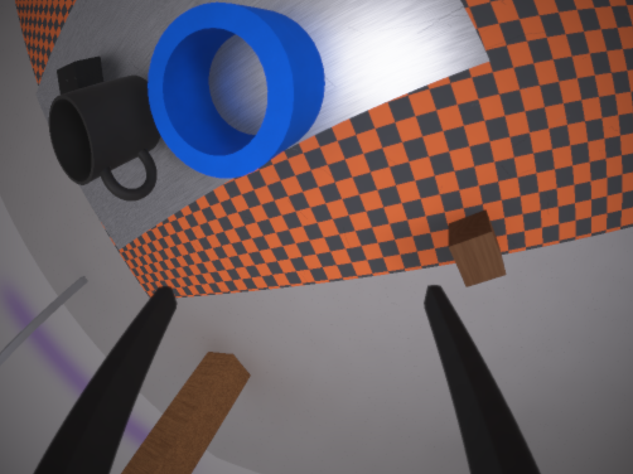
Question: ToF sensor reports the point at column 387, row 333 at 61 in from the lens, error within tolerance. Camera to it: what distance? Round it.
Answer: 61 in

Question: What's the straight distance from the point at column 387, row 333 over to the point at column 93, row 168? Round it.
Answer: ~61 in

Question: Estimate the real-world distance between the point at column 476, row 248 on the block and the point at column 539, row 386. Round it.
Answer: ~75 in

